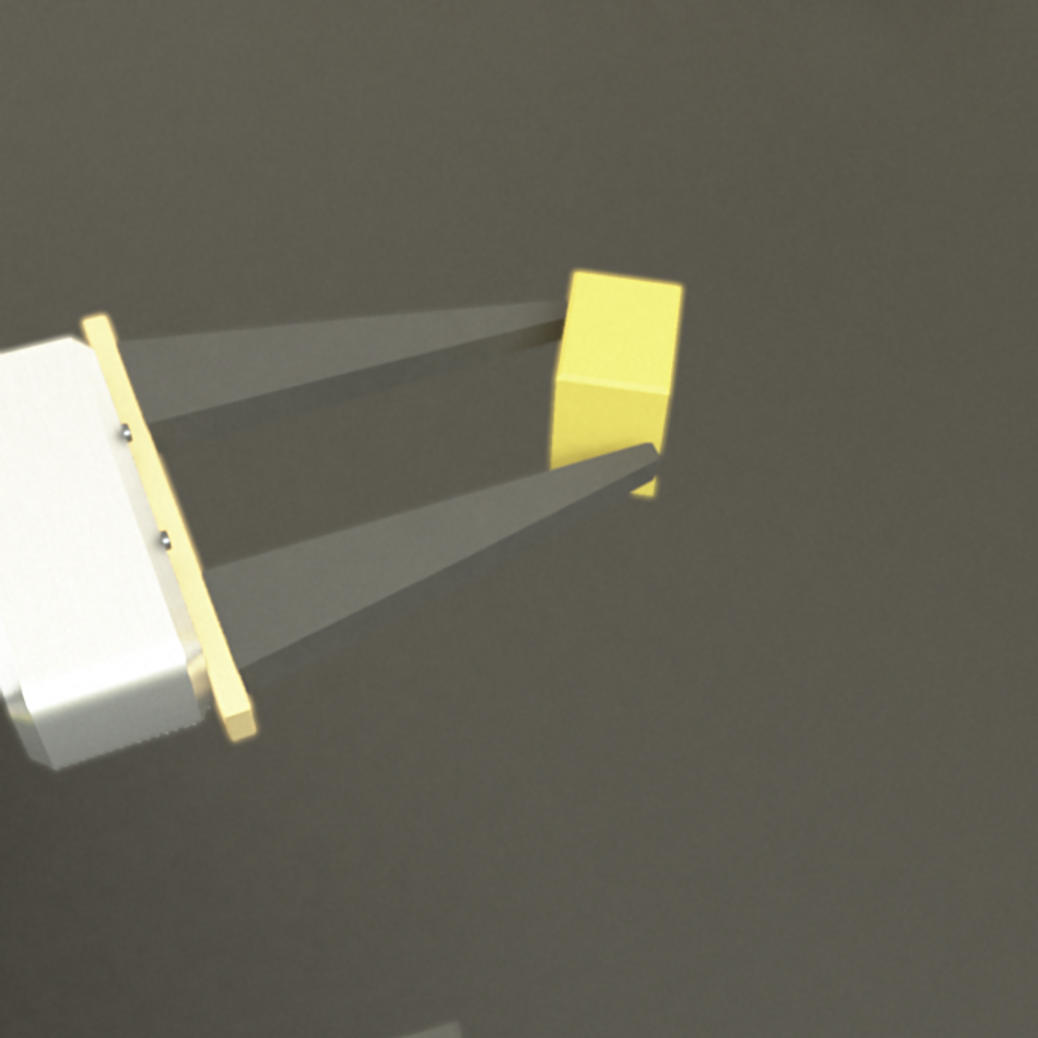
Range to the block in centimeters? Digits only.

40.8

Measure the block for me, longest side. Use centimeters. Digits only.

4.6

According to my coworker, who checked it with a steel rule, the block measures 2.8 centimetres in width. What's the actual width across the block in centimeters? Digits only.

2.8

